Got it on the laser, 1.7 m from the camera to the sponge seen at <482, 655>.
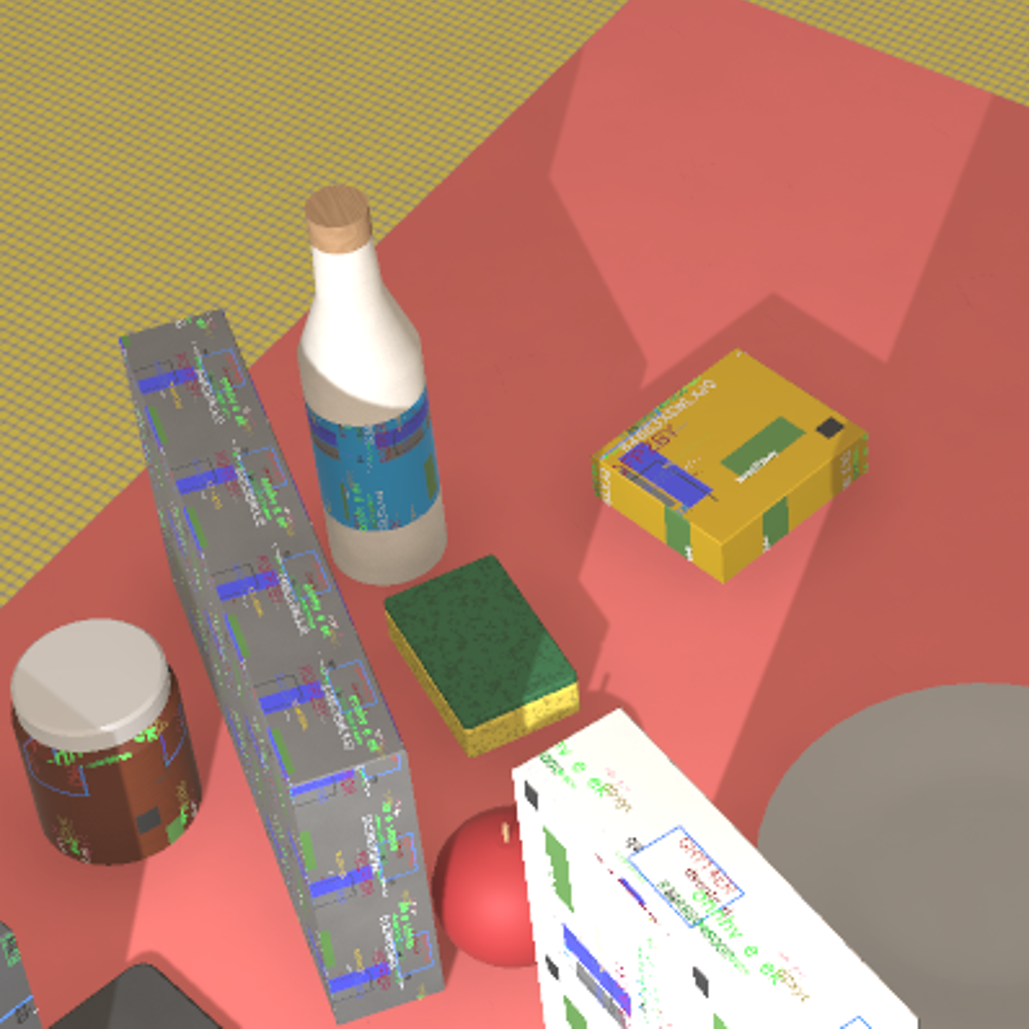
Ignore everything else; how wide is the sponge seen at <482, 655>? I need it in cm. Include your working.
Distance = 170.0 cm (given)
Edge pixels: (425, 691), (537, 618)
Apparent size = √((537 − 425)² + (691 − 618)²) = 134 px
Focal length ≈ 3510 px
Physical size = distance × apparent size / focal length = 170.0 × 134 / 3510 = 6.5 cm
